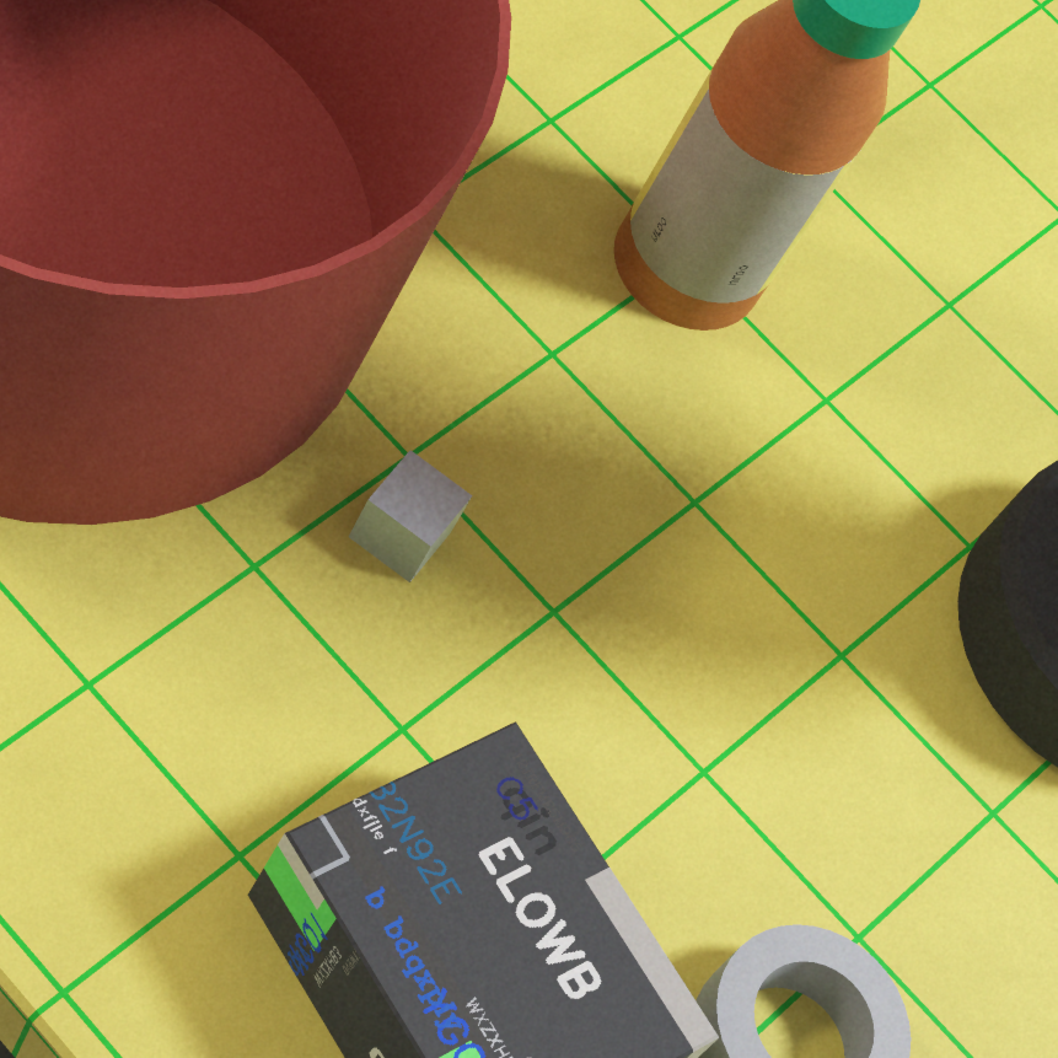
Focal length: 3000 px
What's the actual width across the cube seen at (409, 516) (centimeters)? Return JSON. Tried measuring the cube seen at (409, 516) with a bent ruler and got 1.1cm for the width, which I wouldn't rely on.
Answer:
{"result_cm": 2.2}
